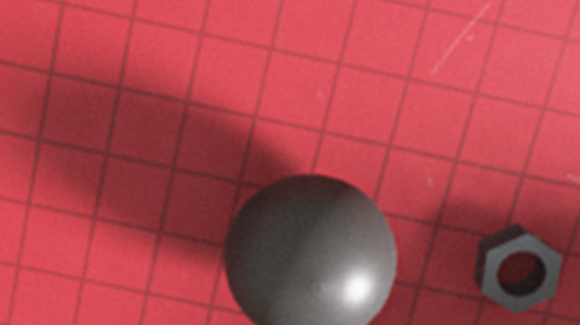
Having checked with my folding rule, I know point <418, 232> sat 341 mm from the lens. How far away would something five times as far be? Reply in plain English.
Going by the figure you gave, it's 1705 mm.

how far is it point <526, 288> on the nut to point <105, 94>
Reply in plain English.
The 3D distance between point <526, 288> on the nut and point <105, 94> comes to 150 mm.

